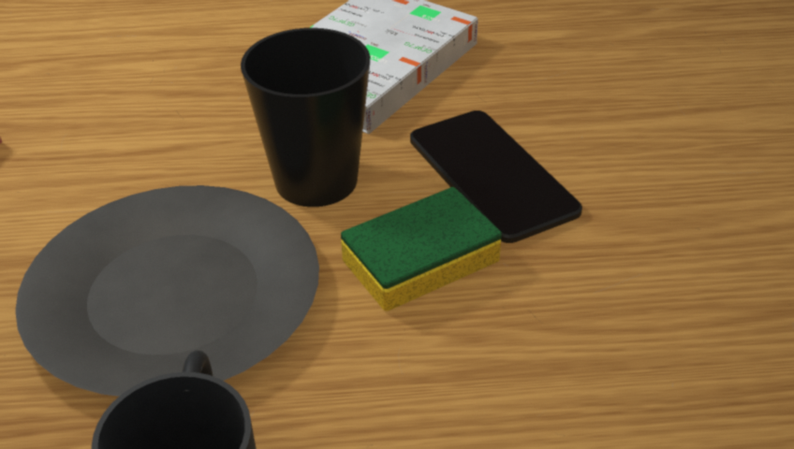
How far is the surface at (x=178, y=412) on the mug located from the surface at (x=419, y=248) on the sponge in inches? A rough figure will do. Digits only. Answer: 8
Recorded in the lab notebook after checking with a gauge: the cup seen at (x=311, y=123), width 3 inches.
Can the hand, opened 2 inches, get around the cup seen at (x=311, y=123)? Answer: No.
